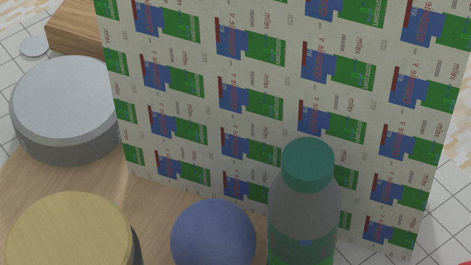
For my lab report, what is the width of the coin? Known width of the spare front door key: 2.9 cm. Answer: approximately 2.2 cm
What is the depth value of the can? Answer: approximately 64.1 cm
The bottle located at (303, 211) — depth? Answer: approximately 51.1 cm
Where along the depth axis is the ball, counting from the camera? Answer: approximately 55.7 cm
